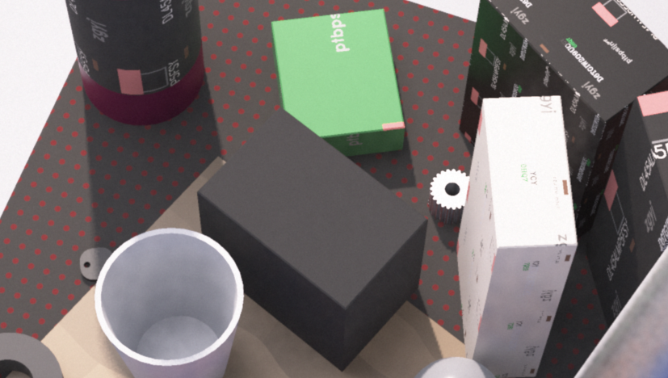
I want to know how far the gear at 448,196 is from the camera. 1.153 metres
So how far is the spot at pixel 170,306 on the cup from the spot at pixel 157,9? 0.174 metres
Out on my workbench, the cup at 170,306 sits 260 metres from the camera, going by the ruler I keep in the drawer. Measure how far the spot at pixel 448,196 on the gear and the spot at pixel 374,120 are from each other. 0.064 metres
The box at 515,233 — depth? 0.958 metres
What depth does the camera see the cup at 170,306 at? 260 metres can't be right. It looks like about 1.127 metres.
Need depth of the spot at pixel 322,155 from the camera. 1.078 metres
